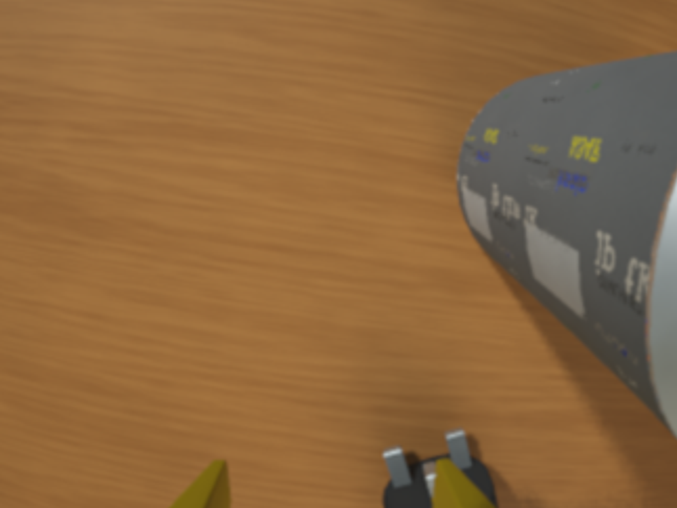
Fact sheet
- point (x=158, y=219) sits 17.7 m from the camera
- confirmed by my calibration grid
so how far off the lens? About 17.7 cm, going by the photo. Is 17.7 m a typo?
